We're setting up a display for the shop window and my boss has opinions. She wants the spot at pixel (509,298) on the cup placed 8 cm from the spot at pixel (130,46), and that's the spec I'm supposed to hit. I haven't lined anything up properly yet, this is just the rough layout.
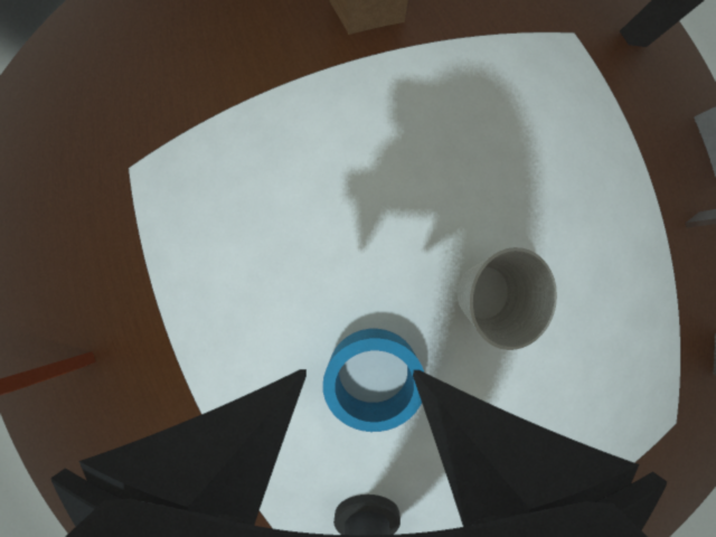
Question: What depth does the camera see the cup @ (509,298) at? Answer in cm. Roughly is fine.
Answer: 31 cm

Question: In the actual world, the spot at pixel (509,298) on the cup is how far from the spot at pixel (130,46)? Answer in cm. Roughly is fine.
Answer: 257 cm

